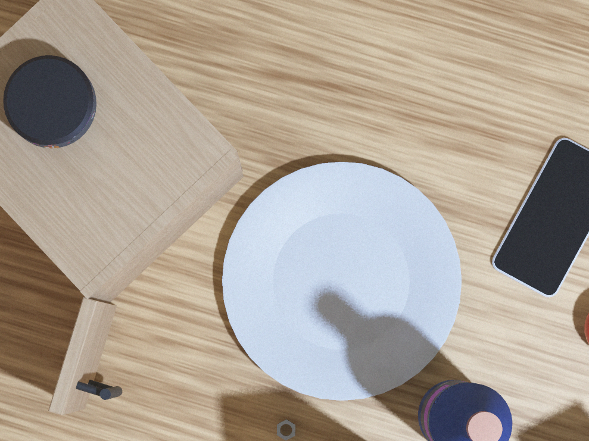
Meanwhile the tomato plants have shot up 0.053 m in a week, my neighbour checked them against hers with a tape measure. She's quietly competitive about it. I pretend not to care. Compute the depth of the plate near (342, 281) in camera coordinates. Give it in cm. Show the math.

Real size ≈ 24.8 cm
Endpoints: (257, 197), (425, 365)
Size in pixels = √((425 − 257)² + (365 − 197)²) = 238 px
Focal length ≈ 1780 px
Depth = focal length × real size / size in pixels = 1780 × 24.8 / 238 = 185.5 cm
